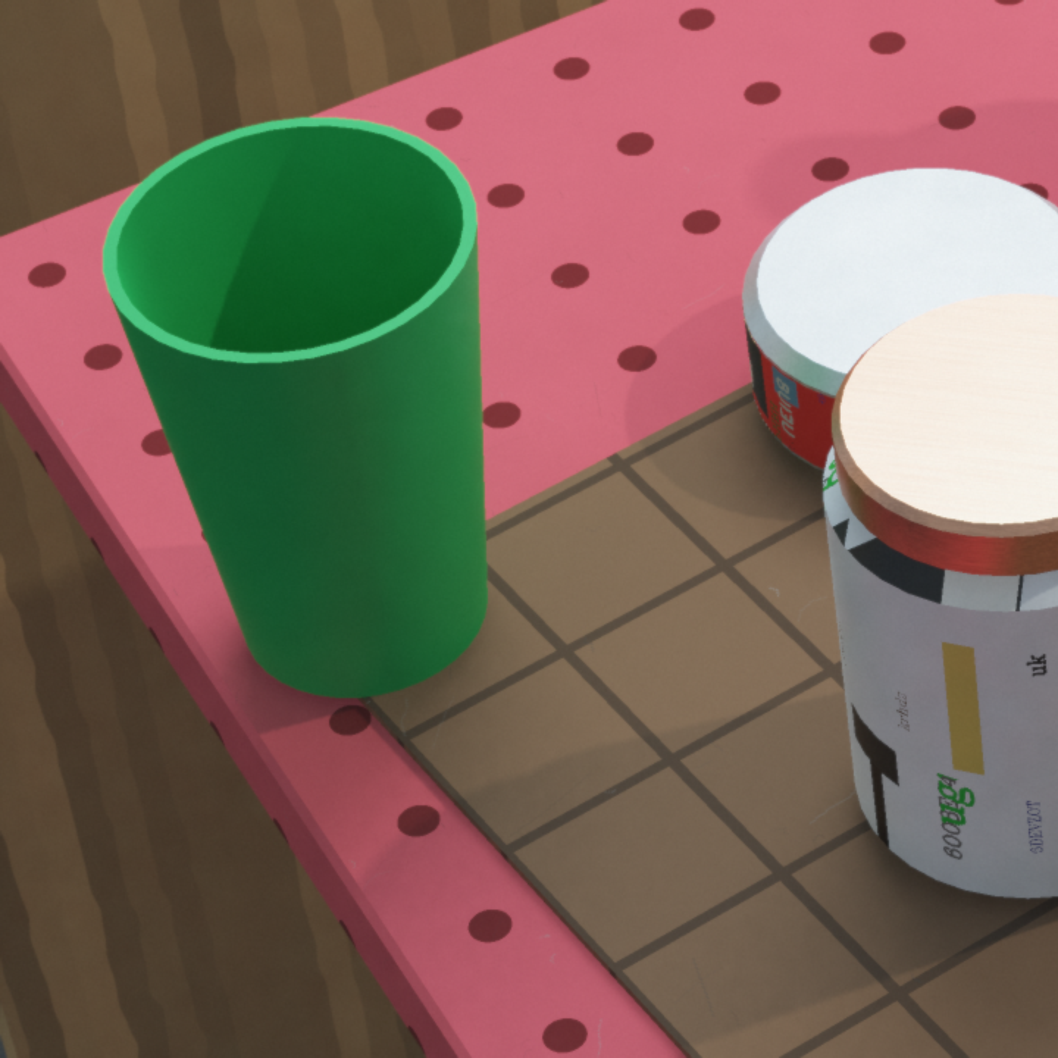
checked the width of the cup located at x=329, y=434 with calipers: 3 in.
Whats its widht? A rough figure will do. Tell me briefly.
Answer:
Using the given value, 3 in.
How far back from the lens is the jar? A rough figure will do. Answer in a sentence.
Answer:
The depth is 43 in.
